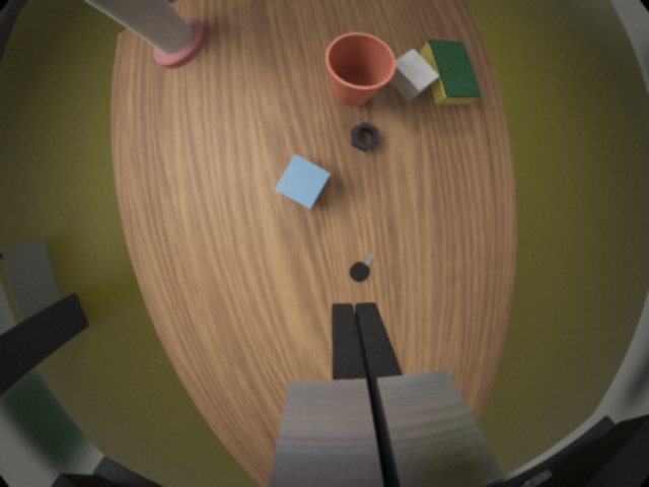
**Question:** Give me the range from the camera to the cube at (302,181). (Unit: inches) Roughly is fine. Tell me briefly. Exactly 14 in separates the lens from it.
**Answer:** Depth: 14 in.

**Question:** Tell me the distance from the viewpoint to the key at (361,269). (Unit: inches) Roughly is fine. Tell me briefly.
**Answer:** Depth: 18 in.

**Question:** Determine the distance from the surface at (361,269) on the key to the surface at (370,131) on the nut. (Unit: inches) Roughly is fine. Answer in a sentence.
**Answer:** I get 10 in.

